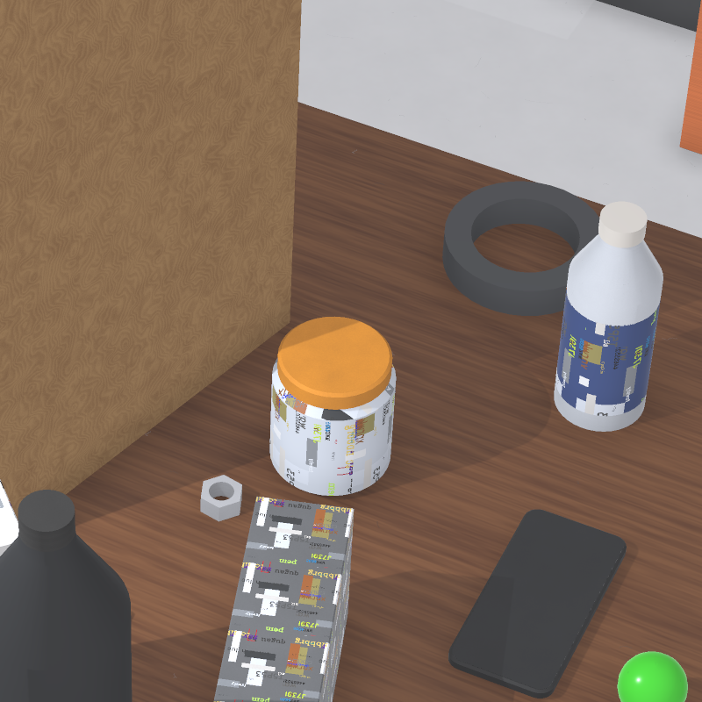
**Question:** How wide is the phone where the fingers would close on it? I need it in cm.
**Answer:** That'd be about 7 centimeters.

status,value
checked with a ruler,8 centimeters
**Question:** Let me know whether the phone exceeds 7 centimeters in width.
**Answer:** yes

